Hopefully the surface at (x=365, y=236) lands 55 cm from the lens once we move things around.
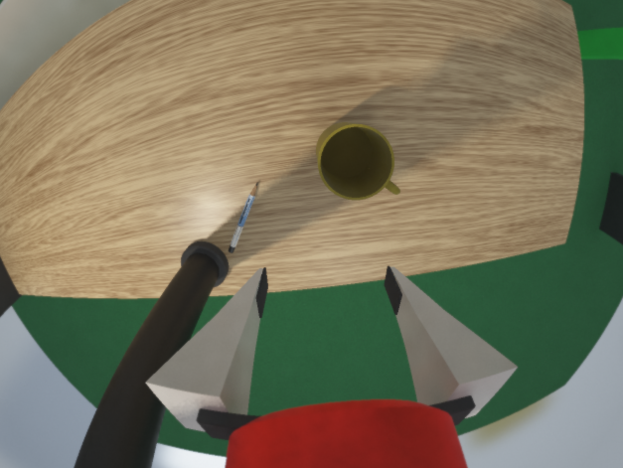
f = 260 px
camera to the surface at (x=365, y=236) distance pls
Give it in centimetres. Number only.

42.6

